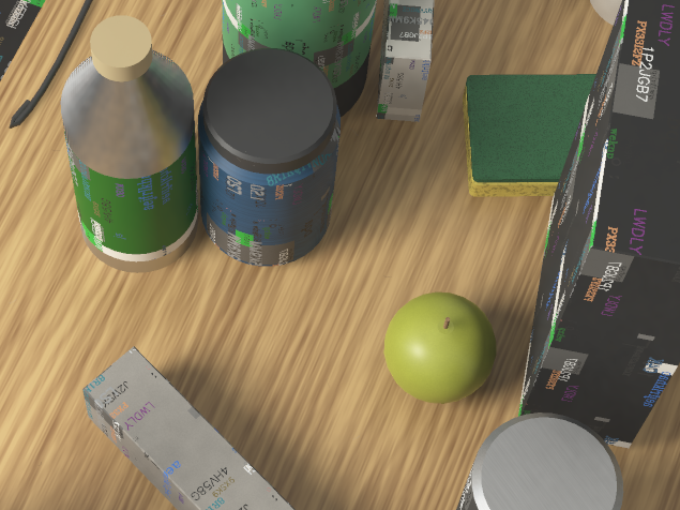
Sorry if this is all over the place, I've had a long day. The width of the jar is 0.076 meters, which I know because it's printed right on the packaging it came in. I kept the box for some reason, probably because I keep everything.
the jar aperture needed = 0.076 meters
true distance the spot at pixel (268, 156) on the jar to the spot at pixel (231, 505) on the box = 0.189 meters
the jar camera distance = 0.957 meters
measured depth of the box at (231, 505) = 0.966 meters
